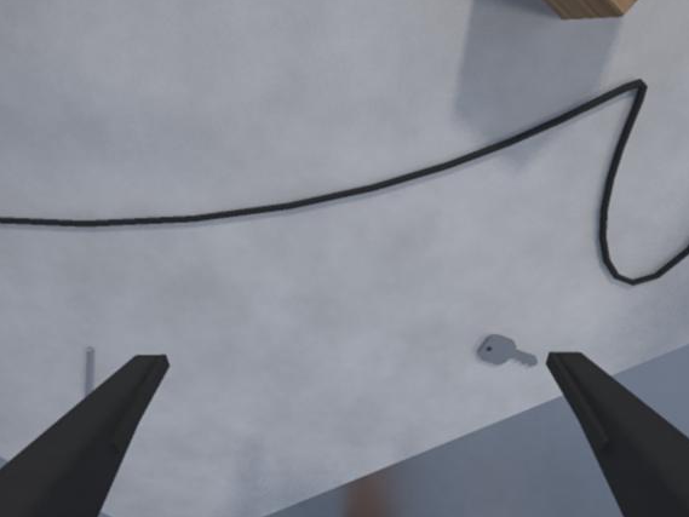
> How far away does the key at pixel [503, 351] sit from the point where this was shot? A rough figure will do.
about 0.25 m
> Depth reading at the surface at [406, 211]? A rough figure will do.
about 0.21 m
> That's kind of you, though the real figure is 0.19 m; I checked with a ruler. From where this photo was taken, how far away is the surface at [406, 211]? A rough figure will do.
0.19 m
